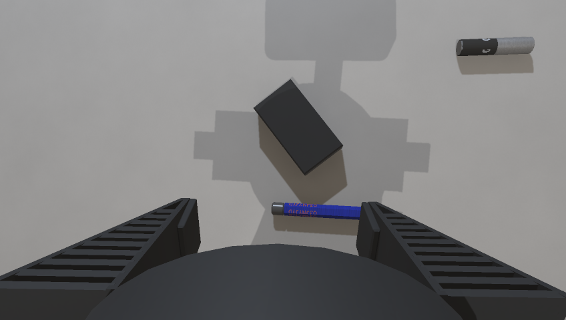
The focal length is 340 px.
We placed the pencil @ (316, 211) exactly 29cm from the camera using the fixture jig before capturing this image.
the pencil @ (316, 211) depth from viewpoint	29cm.
